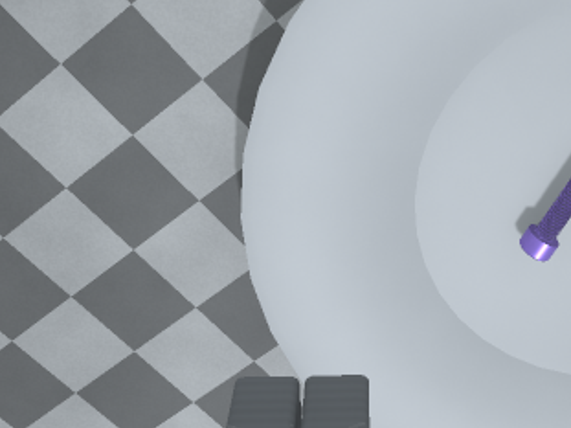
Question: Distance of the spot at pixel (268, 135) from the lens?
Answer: Roughly 20.3 centimetres

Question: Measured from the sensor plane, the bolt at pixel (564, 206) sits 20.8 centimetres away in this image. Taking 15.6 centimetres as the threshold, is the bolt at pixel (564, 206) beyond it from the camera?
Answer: Yes

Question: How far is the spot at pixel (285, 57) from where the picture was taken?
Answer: Roughly 19.3 centimetres

